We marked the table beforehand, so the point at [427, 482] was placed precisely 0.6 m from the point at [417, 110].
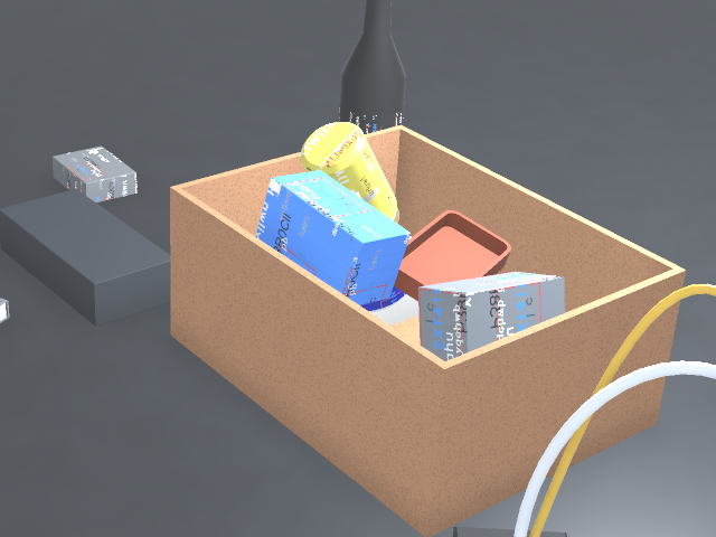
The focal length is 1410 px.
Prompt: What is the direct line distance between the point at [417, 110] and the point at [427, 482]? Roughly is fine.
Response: 0.6 m

